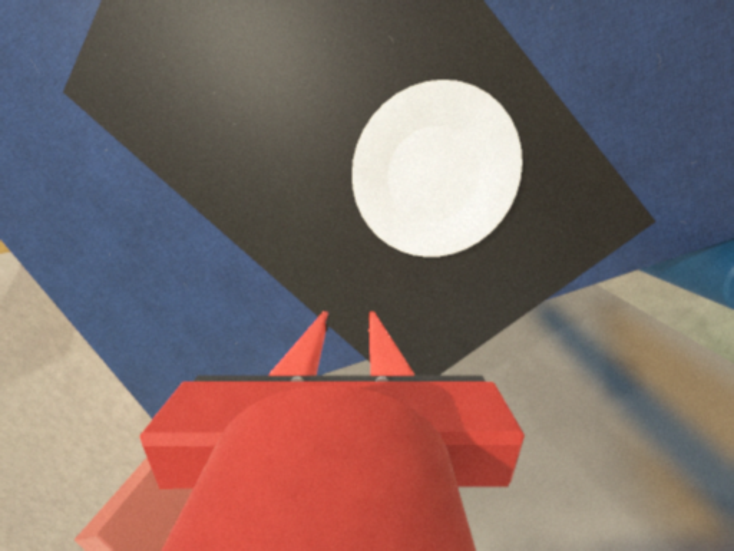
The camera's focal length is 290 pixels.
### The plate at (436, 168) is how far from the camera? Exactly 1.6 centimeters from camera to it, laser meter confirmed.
That 1.6 centimeters doesn't fit this picture. I'd estimate 34 centimeters.

